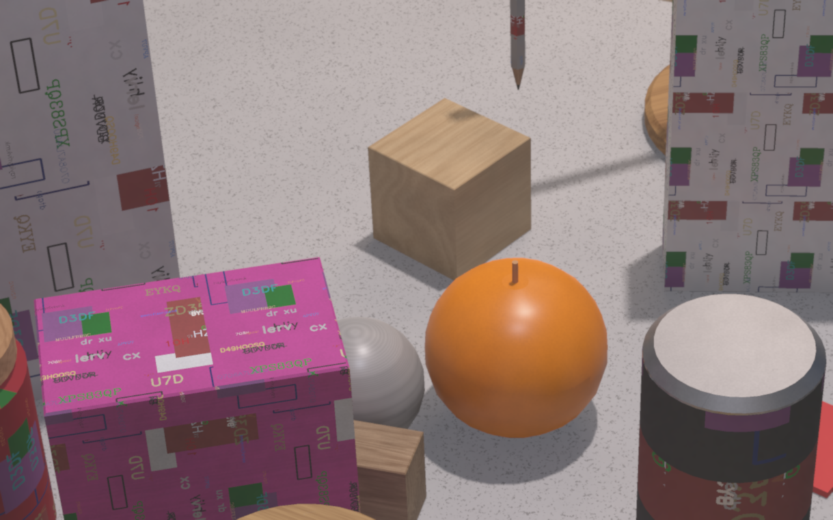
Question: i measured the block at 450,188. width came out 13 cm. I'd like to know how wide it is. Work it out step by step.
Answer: Real span = 13.0 cm, as given
Answer: 13.0 cm
